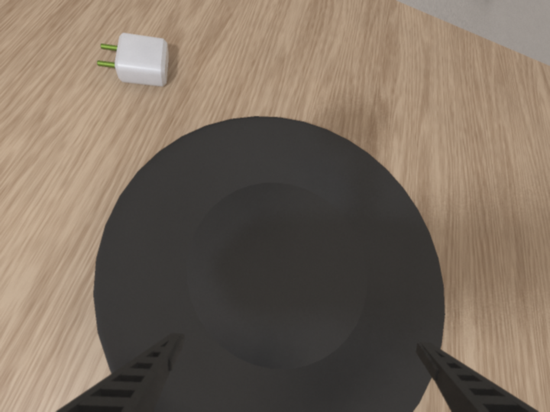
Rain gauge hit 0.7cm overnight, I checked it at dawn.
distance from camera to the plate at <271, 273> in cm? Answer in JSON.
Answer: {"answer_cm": 21.6}
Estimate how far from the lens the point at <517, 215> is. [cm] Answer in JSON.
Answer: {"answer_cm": 30.1}
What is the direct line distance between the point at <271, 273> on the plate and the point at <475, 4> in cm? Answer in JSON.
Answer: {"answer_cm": 257.6}
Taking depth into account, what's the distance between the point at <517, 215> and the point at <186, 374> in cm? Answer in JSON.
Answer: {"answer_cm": 33.2}
